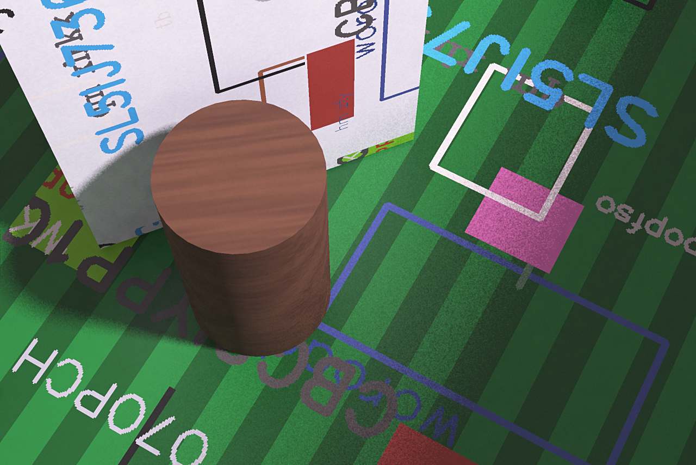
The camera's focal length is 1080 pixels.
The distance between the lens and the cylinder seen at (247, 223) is 23.5cm.
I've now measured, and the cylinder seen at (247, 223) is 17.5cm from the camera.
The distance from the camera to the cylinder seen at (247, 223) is 17.5cm.
